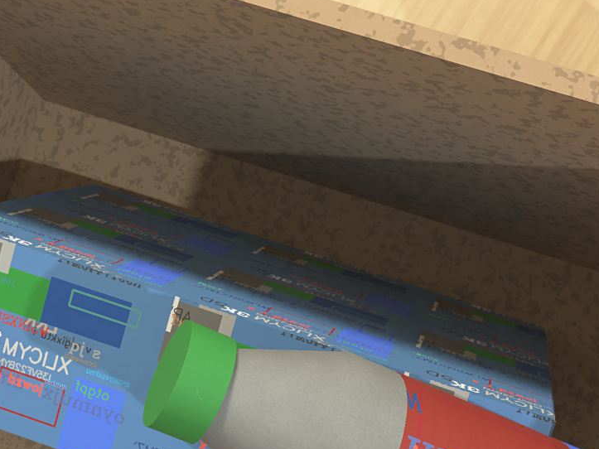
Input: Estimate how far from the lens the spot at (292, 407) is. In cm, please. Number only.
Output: 32.4
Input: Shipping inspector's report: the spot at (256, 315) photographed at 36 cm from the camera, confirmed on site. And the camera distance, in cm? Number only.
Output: 36
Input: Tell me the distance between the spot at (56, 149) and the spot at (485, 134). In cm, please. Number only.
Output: 22.6
